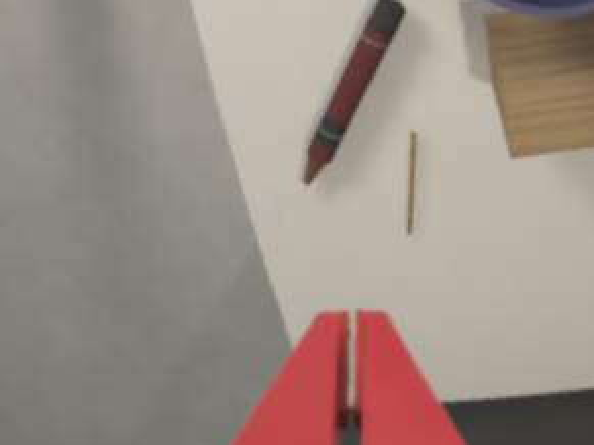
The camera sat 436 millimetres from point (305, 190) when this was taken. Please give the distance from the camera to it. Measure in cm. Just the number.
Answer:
43.6
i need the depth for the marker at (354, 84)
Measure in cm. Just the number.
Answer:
35.4
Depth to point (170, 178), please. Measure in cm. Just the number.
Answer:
154.8
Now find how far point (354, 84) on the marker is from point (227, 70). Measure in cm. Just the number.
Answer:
7.9
